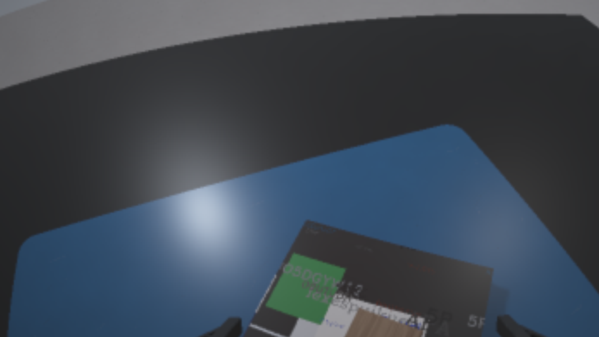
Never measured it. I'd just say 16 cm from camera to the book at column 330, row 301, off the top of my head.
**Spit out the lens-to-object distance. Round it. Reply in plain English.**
24 cm or so.

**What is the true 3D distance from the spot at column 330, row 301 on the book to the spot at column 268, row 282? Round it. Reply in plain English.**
Somewhere around 5 cm.

